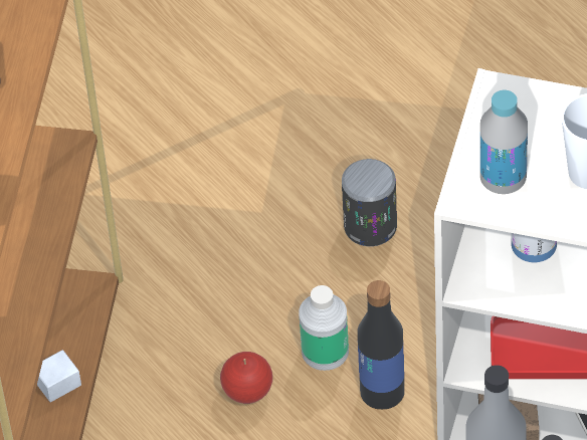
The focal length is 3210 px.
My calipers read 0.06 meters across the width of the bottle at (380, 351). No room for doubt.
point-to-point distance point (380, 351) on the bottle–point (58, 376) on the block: 0.45 meters.
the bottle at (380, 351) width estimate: 0.06 meters.
